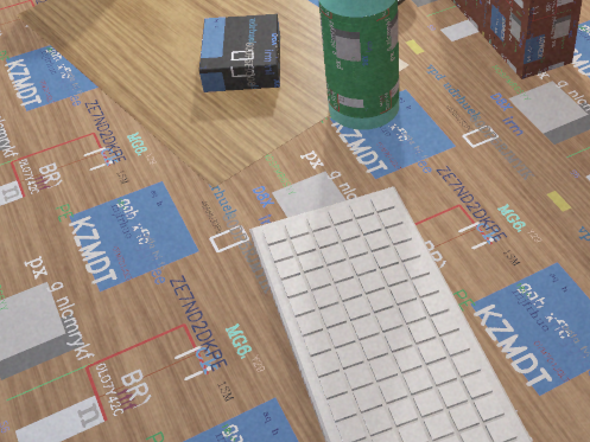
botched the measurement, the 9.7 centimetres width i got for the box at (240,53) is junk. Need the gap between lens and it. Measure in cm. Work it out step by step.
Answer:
True span ~ 7.7 cm
Endpoints: (201, 55), (279, 50)
Span in the image = sqrt((279 - 201)**2 + (55 - 50)**2) = 78 px
Focal length ~ 900 px
Distance = focal length * true span / span in the image = 900 * 7.7 / 78 = 88.8 cm
